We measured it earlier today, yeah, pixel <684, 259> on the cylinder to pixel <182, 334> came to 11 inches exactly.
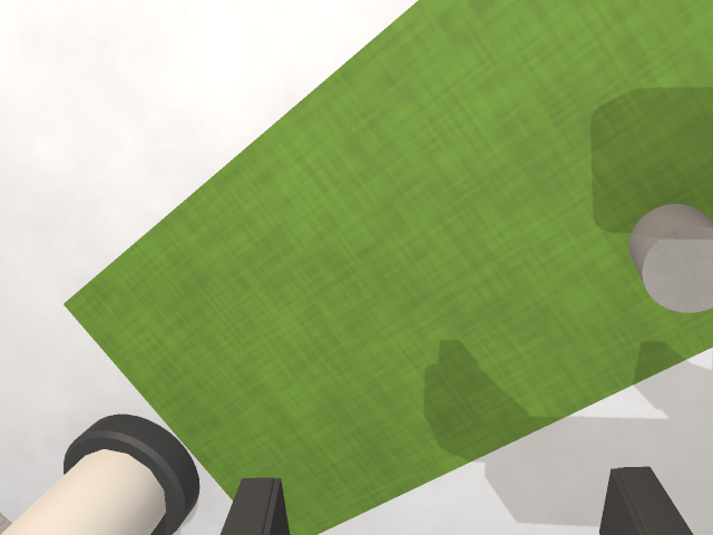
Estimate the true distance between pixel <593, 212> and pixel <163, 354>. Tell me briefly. 10.5 inches
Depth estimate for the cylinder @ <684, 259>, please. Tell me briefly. 9.6 inches.
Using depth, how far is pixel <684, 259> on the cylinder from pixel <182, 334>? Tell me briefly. From what you told me, 11 inches.
